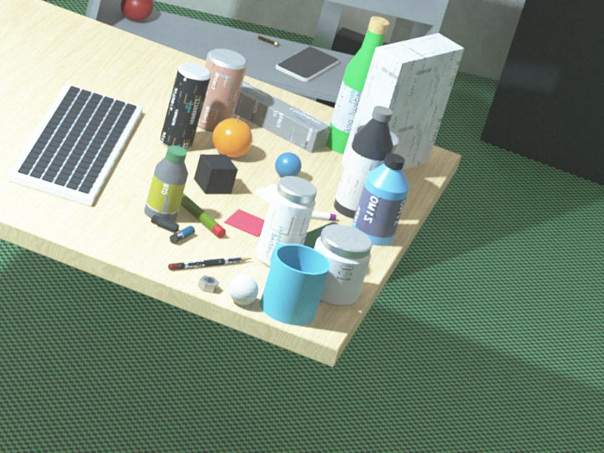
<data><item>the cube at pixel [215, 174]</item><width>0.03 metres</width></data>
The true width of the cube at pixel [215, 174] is 0.03 metres.
